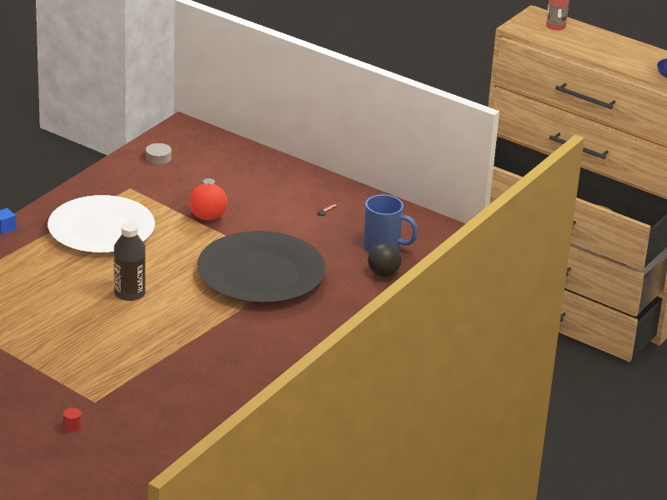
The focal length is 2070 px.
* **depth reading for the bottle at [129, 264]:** 382 centimetres
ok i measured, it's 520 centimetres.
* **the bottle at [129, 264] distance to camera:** 520 centimetres
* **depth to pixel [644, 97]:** 701 centimetres
